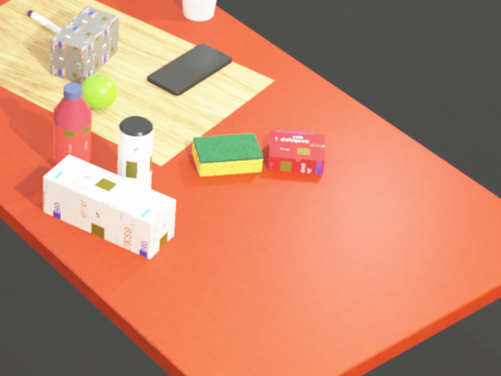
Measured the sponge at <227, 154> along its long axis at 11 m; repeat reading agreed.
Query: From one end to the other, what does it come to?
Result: I think there's been a mix-up: it looks like 11 cm, not 11 m.
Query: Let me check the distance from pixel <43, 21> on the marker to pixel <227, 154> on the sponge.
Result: Approximately 52 cm.
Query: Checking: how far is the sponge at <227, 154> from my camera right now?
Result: Approximately 265 cm.
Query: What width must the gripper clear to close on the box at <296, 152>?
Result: Approximately 9 cm.
